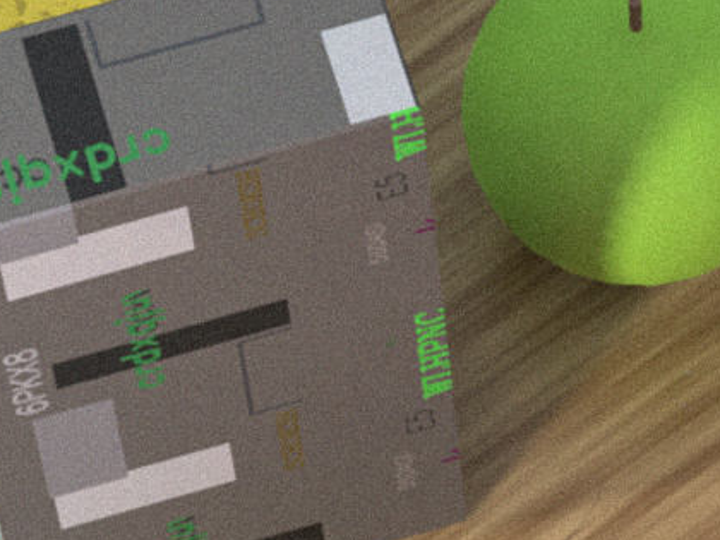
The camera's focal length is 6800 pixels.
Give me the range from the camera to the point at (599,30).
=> approximately 1.3 m
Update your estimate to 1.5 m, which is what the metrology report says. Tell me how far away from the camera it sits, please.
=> 1.5 m
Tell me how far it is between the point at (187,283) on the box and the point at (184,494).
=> approximately 0.095 m
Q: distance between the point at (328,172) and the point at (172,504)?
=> approximately 0.136 m
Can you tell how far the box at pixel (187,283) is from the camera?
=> approximately 1.392 m
